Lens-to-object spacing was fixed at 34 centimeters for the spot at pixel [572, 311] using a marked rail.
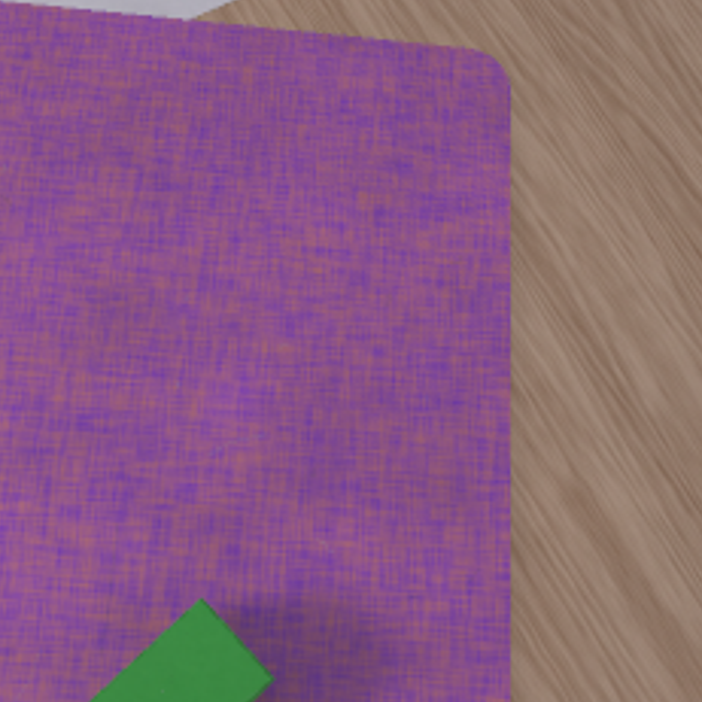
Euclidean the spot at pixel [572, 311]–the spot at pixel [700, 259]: 4.4 centimeters
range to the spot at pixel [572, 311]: 34 centimeters
